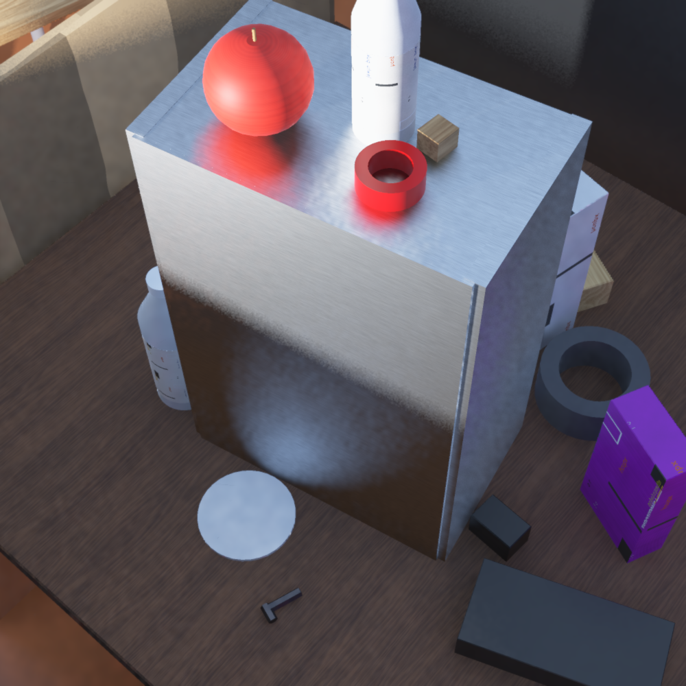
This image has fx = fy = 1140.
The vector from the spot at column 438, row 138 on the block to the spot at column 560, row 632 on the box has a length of 492 mm.
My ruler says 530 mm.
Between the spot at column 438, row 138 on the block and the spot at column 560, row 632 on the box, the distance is 530 mm.
